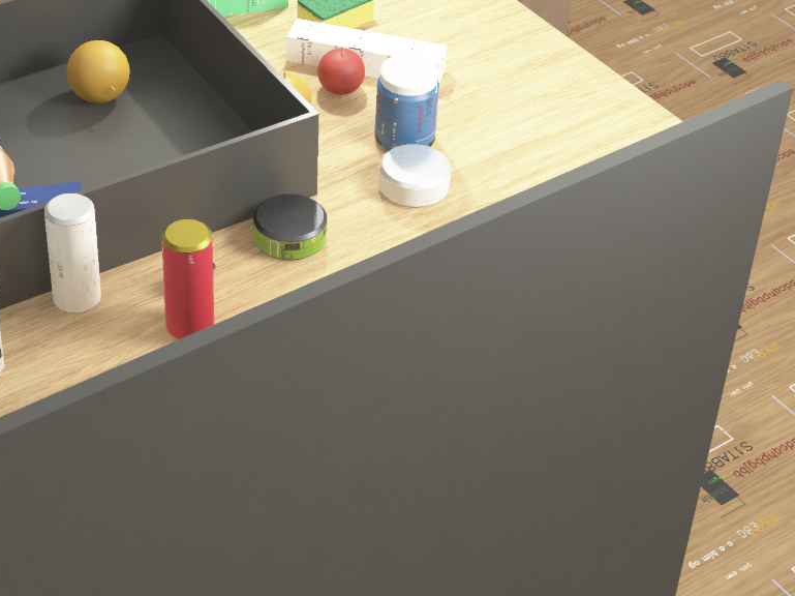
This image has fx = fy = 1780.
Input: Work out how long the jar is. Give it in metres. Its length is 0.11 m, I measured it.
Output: You said it's 0.11 m.
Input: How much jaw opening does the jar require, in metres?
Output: 0.07 m wide.
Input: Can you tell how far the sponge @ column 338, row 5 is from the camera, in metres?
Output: 2.42 m.
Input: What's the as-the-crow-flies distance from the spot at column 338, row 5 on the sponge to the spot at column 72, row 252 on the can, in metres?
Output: 0.66 m
